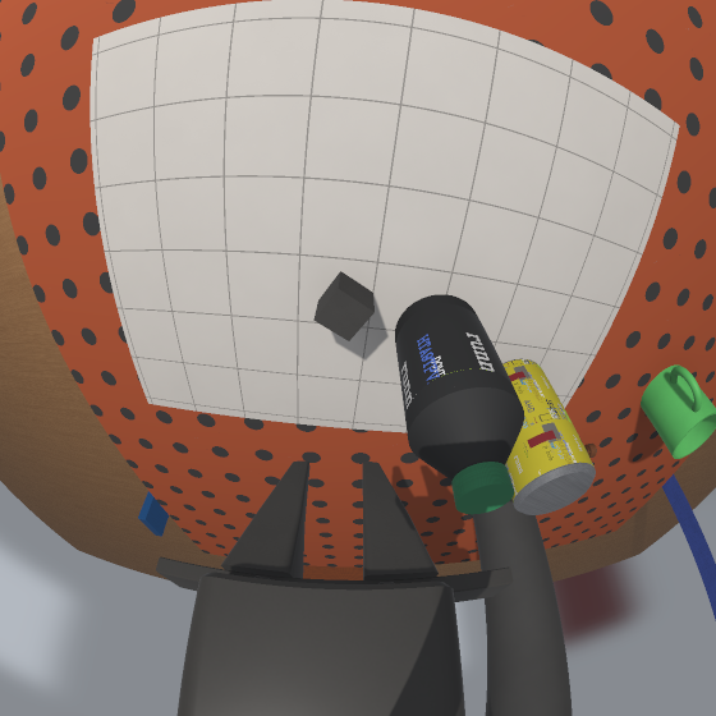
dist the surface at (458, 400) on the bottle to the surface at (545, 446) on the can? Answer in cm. ~10 centimeters
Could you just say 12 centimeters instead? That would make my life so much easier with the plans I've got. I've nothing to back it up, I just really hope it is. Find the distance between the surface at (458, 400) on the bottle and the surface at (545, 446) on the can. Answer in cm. Around 10 centimeters, point to point.
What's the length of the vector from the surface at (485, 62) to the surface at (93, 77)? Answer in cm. About 27 centimeters apart.
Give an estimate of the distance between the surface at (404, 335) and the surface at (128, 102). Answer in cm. They're about 26 centimeters apart.
